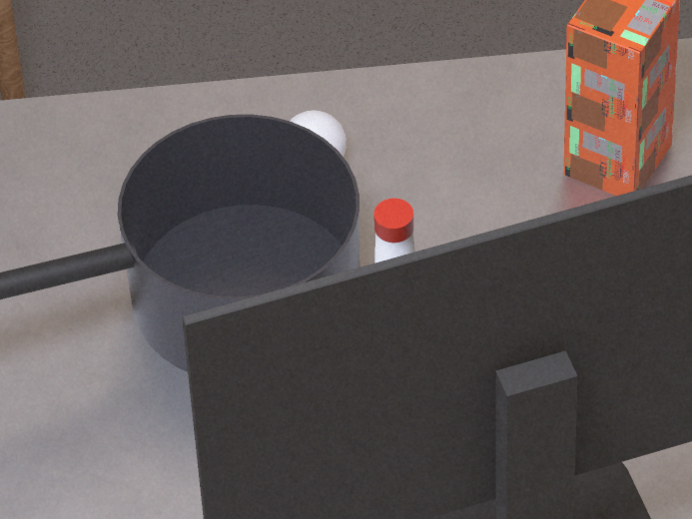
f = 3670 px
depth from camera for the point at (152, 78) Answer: 4.53 metres
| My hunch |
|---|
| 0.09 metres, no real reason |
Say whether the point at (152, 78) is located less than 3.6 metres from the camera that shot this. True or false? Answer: false
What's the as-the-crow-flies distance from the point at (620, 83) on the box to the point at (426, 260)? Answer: 0.53 metres
